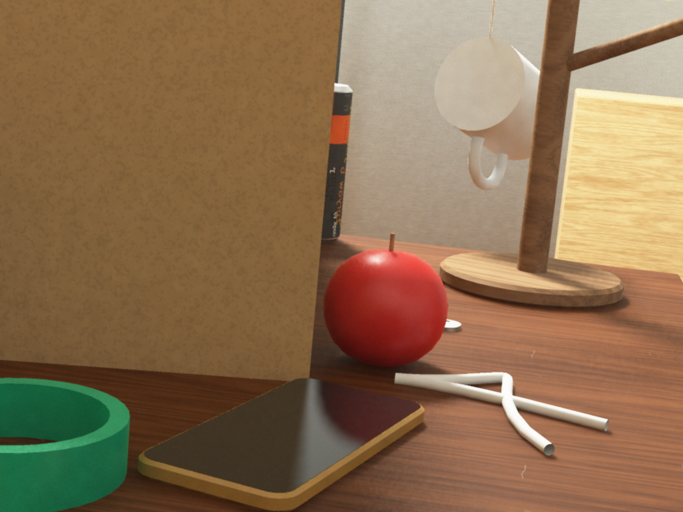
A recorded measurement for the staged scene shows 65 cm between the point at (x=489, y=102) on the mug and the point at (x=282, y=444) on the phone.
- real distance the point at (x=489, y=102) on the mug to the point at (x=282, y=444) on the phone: 65 cm
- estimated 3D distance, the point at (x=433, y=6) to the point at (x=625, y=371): 442.3 cm
